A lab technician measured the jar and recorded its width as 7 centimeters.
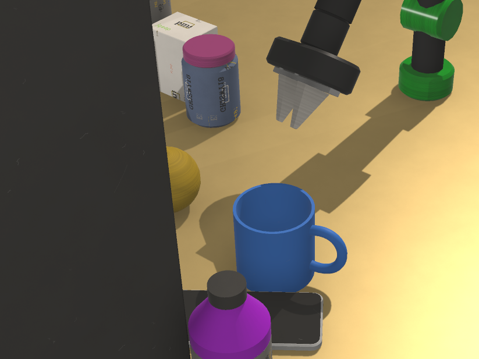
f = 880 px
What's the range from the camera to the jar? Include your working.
Physical span ~ 7.0 cm (as stated)
Edge pixels: (183, 82), (238, 79)
Span in pixels = sqrt((238 - 183)**2 + (82 - 79)**2) = 55 px
Distance from the camera = focal length * physical span / span in pixels = 880 * 7.0 / 55 = 112.0 cm
